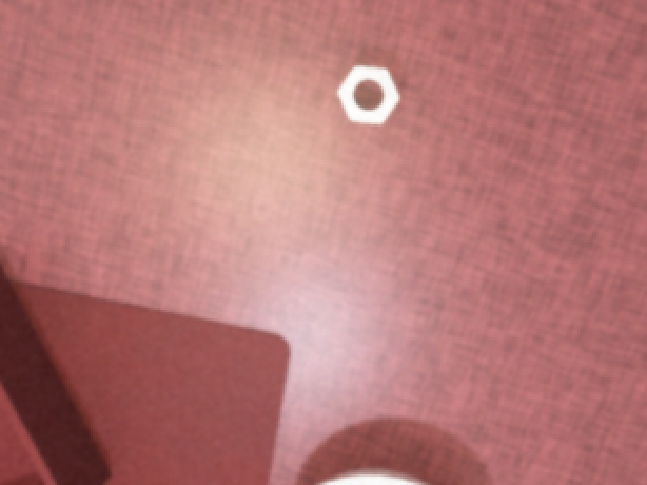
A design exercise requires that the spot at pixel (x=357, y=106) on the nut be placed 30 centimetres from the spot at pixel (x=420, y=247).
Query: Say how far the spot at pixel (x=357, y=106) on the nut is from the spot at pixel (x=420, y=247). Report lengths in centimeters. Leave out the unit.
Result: 8.3
